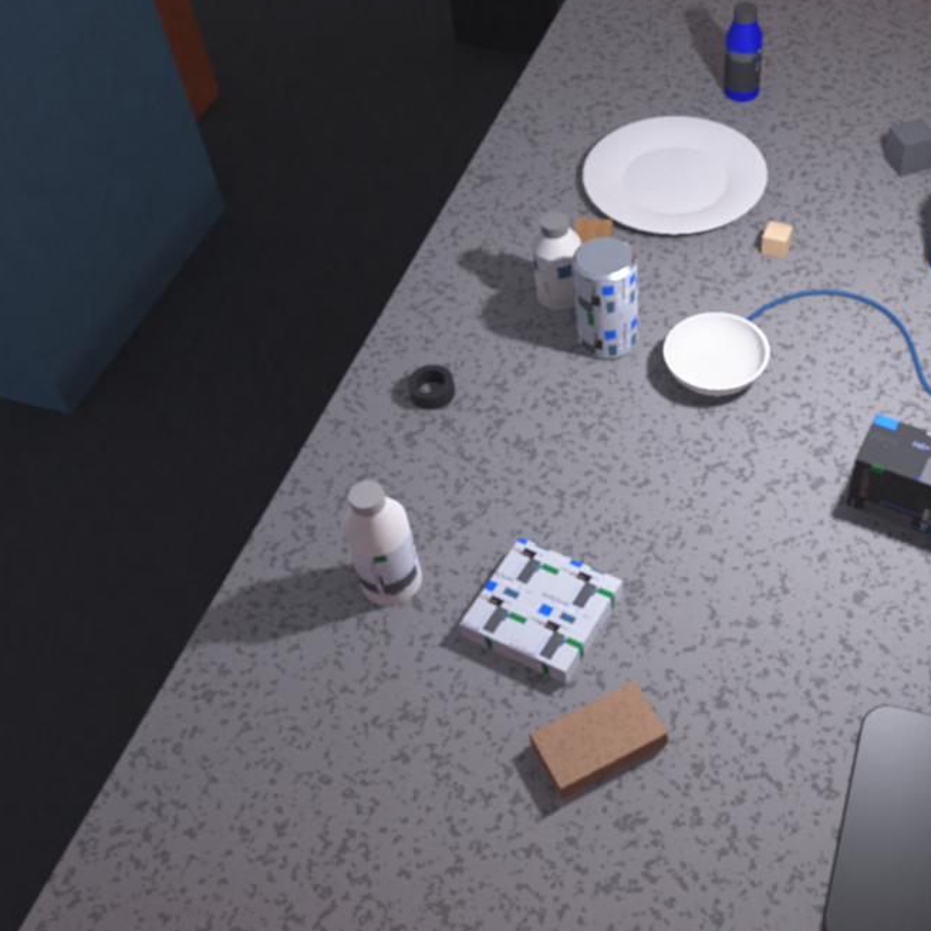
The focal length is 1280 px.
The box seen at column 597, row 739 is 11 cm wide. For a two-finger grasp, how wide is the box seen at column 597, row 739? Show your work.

True size = 11.0 cm, as given
No estimate is needed, so the answer is 11.0 cm.
